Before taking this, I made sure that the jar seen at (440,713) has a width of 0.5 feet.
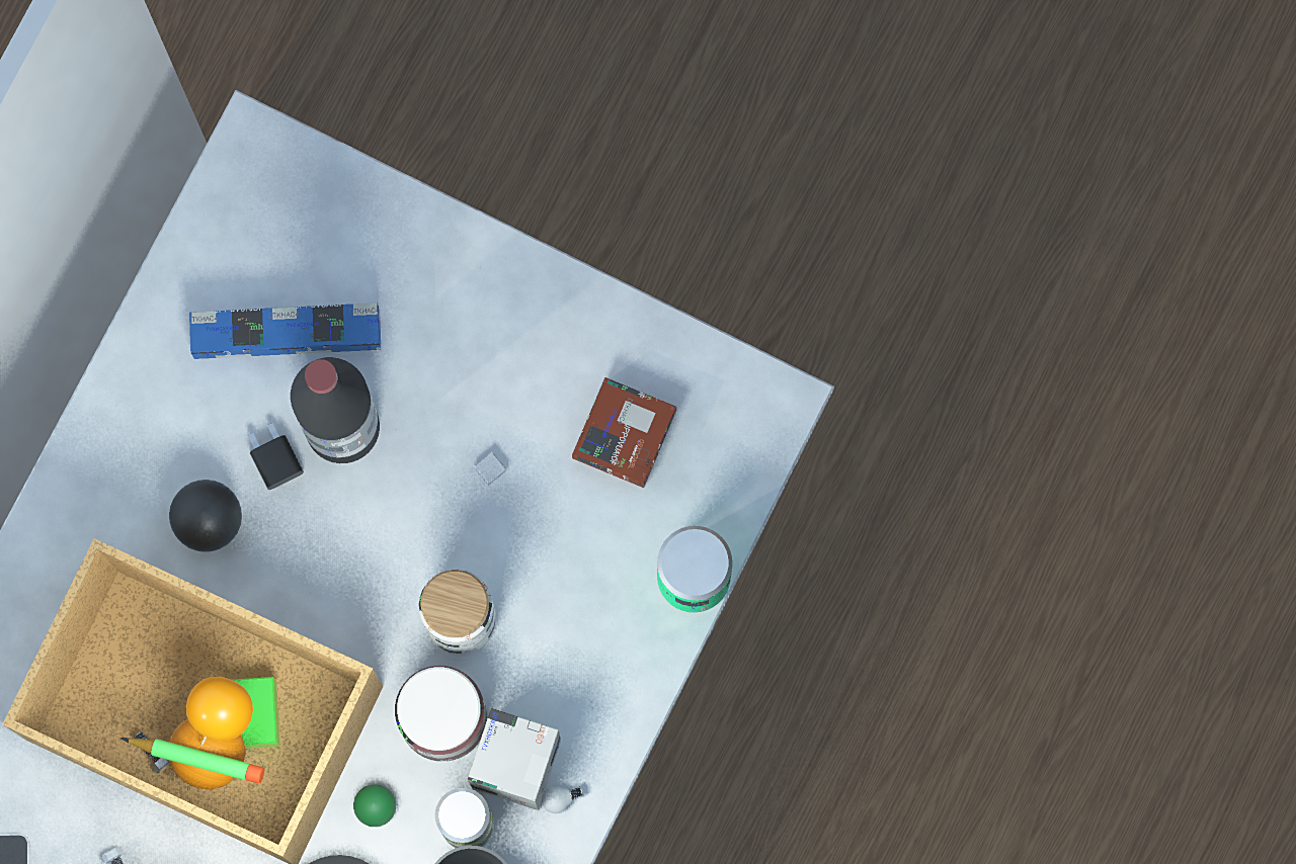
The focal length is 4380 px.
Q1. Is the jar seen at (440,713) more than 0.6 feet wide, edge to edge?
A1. Nope.

